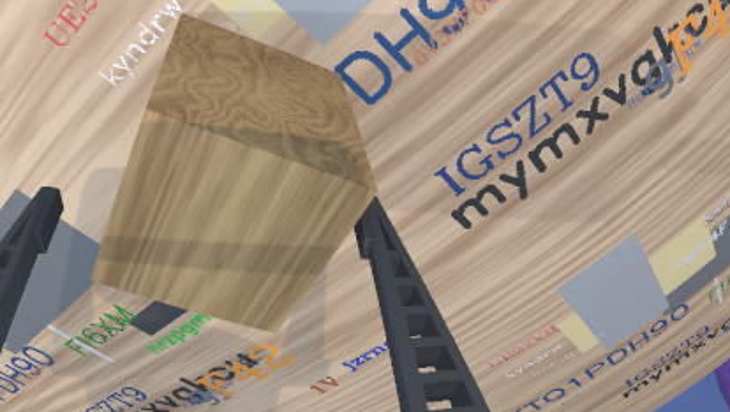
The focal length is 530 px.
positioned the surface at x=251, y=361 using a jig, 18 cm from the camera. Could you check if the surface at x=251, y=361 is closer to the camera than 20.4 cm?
yes

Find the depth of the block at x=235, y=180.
~7.8 cm

